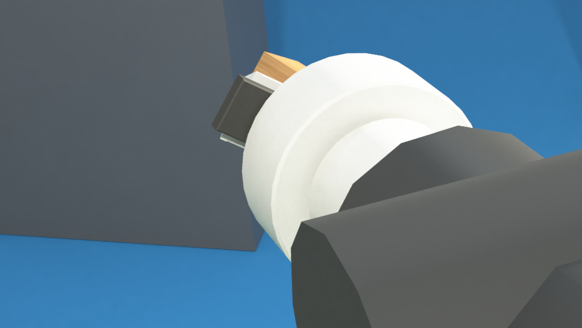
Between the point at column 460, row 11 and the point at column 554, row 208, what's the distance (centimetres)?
About 243.1 cm.
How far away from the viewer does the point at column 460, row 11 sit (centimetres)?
About 277.2 cm.
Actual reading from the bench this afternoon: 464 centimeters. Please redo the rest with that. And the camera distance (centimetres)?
464 cm.
